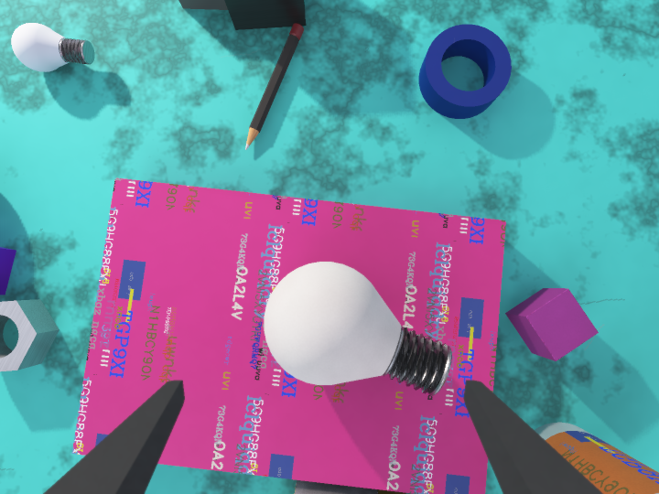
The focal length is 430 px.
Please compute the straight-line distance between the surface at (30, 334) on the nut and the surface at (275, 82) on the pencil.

Around 20.2 cm

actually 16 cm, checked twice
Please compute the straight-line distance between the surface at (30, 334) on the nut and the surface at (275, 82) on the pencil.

16 cm

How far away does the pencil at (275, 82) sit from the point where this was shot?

Around 21 cm

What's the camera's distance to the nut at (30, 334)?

Around 18.9 cm

